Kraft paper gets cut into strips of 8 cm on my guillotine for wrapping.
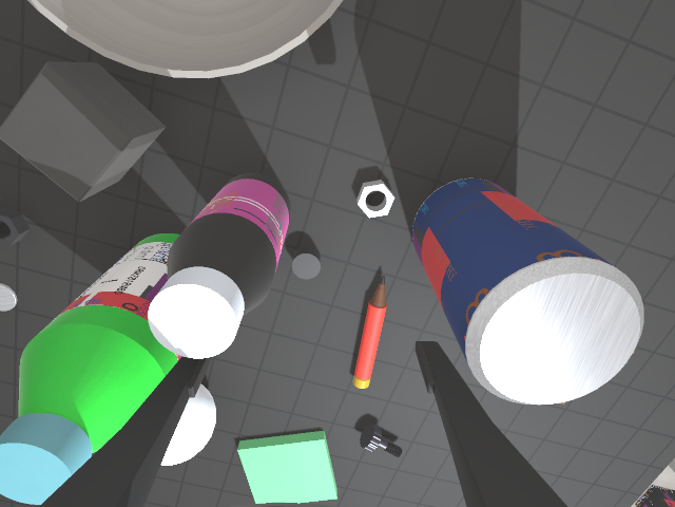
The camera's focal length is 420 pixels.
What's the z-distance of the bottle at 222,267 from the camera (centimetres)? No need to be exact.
15 cm.
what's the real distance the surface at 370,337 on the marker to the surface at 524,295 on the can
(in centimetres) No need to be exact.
15 cm.
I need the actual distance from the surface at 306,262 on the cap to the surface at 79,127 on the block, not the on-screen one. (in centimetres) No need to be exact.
14 cm.
